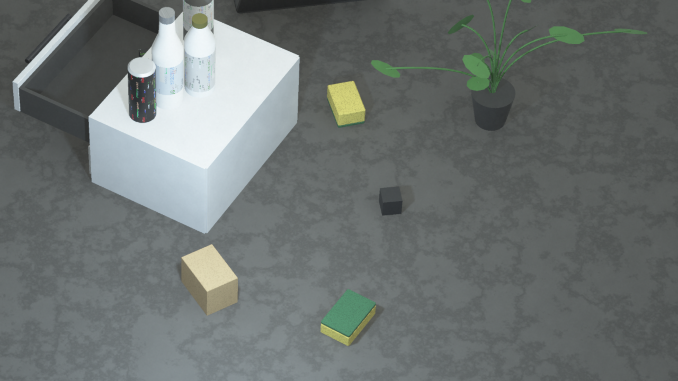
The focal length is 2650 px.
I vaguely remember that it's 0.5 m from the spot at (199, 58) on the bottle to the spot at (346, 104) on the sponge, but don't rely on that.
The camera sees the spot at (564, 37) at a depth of 5.2 m.
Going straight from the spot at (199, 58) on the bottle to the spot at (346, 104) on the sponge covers 0.4 m.
